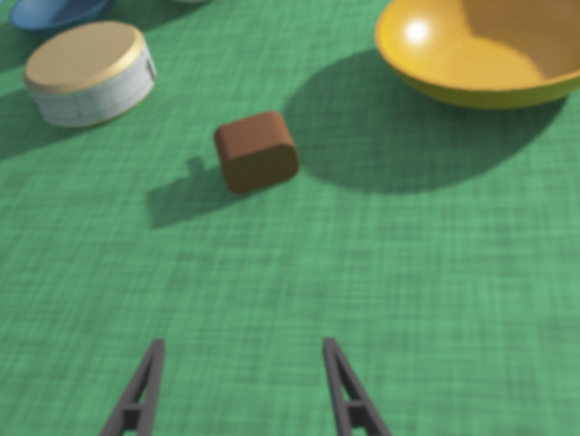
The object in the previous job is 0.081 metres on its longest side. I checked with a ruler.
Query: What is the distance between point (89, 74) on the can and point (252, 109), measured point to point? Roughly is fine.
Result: Roughly 0.11 metres in a straight line.
